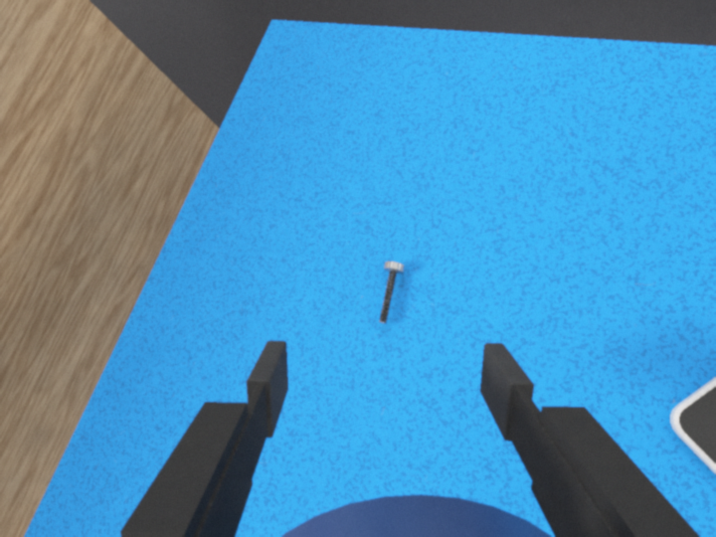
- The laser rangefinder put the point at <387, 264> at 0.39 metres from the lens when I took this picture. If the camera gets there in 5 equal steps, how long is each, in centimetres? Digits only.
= 7.8
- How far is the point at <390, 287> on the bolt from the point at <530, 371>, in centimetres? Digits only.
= 13.7
